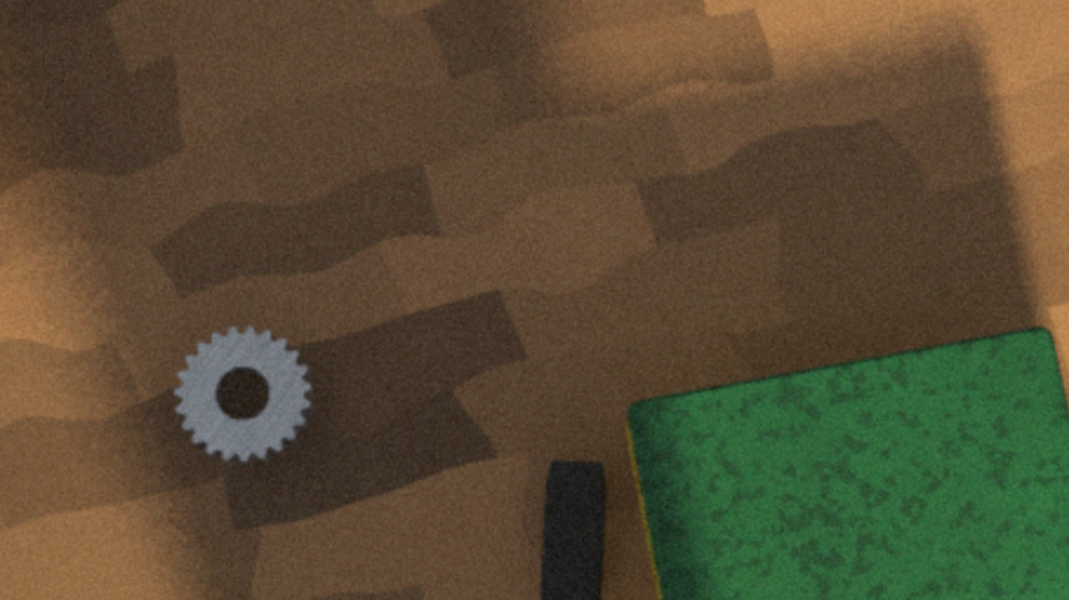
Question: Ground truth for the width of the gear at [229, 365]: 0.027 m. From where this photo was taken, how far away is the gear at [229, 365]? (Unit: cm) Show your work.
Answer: Physical span ≈ 2.7 cm (given)
Edge pixels: (197, 444), (291, 351)
Span in the image = sqrt((291 - 197)^2 + (444 - 351)^2) = 132 px
Focal length ≈ 2920 px
Depth = focal length * physical span / span in the image = 2920 * 2.7 / 132 = 59.7 cm
